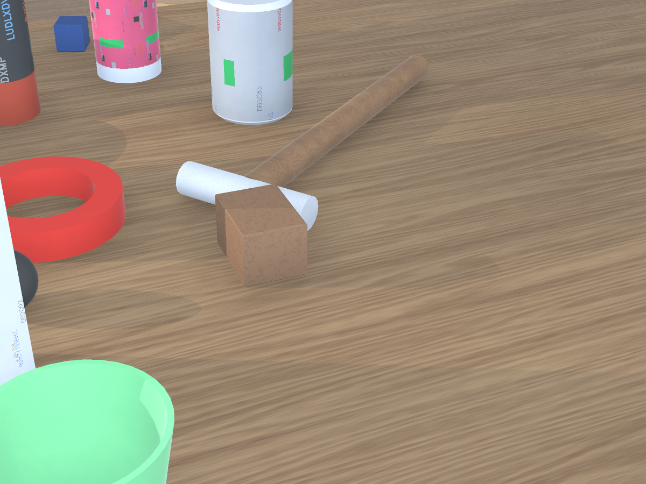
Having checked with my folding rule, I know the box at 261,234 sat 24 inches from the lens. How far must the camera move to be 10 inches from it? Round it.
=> 14 inches.
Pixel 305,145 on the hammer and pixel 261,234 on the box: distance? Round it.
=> 7 inches.
